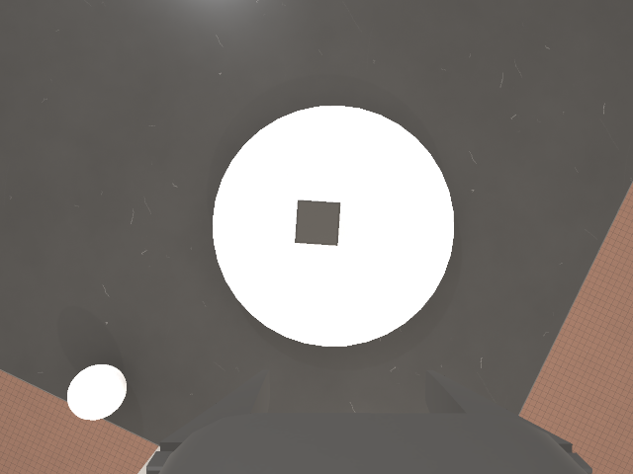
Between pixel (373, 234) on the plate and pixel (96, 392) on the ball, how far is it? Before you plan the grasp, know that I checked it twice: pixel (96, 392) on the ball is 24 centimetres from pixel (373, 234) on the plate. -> 24 centimetres
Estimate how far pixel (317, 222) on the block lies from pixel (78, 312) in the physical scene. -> 21.6 centimetres
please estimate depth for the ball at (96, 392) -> 29.3 centimetres
